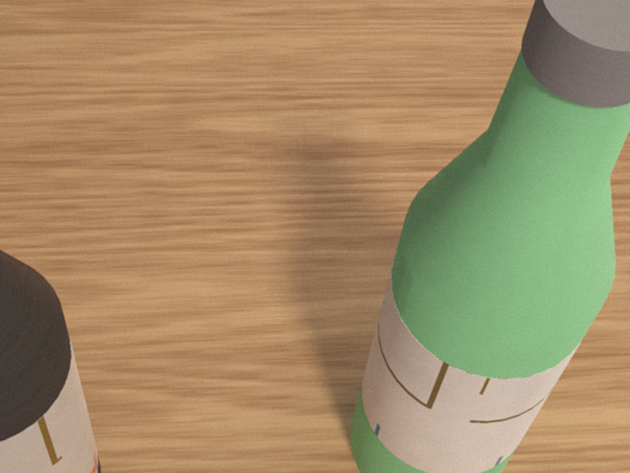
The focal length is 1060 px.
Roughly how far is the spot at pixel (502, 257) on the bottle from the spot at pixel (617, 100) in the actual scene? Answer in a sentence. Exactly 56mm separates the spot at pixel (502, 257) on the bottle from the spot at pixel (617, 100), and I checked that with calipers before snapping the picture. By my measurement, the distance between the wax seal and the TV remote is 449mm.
In the real scene, the spot at pixel (502, 257) on the bottle and the spot at pixel (617, 100) are separated by 56mm, point to point.

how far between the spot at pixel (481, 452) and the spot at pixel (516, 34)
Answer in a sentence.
The segment joining the spot at pixel (481, 452) and the spot at pixel (516, 34) has a length of 262mm.

